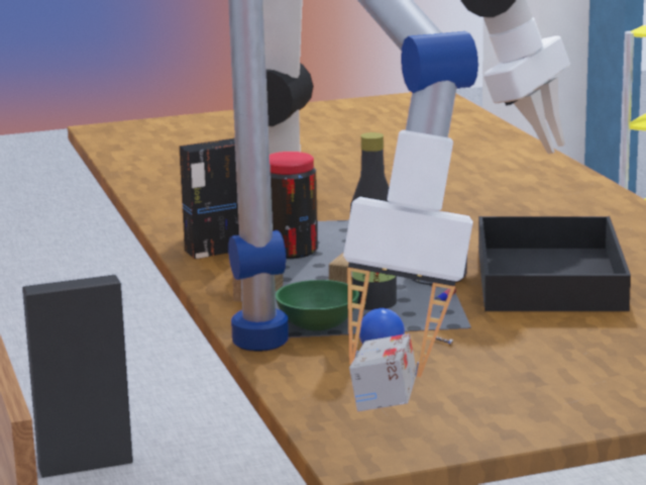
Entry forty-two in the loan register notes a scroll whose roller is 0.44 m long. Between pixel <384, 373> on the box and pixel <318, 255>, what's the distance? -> 0.88 m
